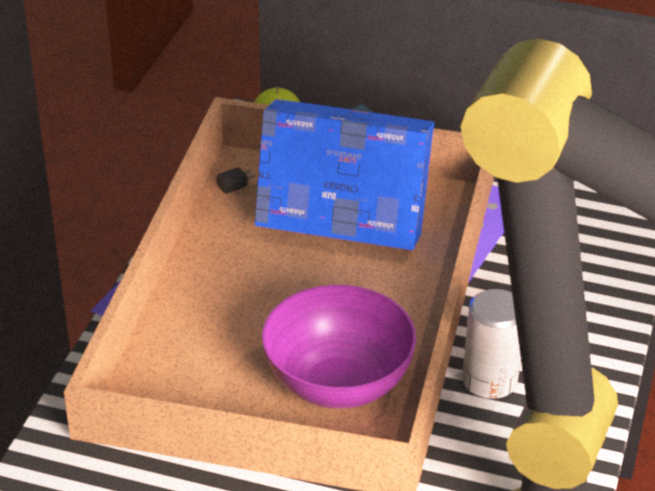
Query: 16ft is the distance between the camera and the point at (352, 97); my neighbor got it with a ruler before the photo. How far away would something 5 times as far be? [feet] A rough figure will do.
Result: 80ft
